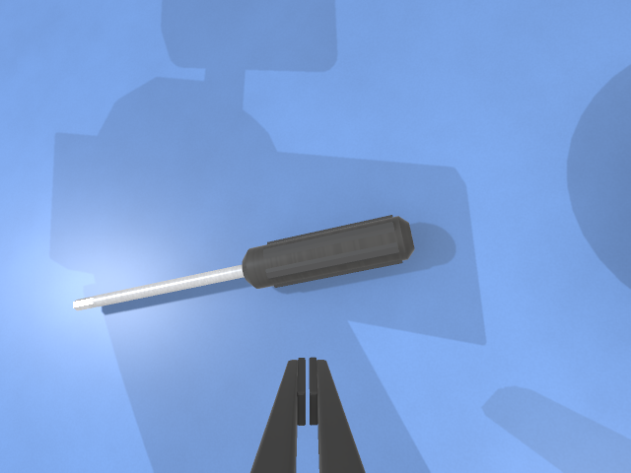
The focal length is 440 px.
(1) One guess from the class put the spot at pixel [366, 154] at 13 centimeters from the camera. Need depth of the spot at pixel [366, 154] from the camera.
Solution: Maybe 17 centimeters.
